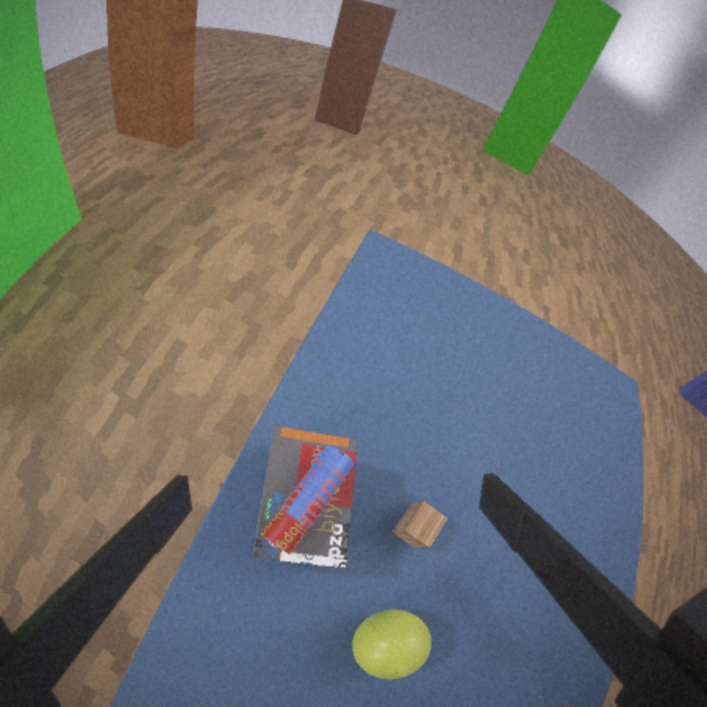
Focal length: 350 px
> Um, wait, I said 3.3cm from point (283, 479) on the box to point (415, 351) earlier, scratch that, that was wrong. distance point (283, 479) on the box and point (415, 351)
~20.3cm
